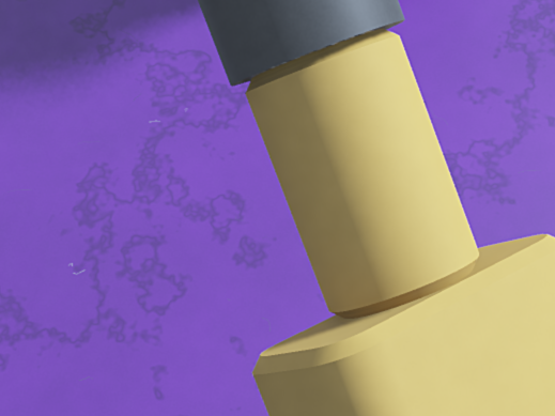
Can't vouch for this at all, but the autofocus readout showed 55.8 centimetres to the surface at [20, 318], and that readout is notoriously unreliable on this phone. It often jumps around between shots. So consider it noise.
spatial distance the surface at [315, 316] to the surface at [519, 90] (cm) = 14.7
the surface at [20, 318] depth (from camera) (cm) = 61.6
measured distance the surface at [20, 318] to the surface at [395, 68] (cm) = 30.5
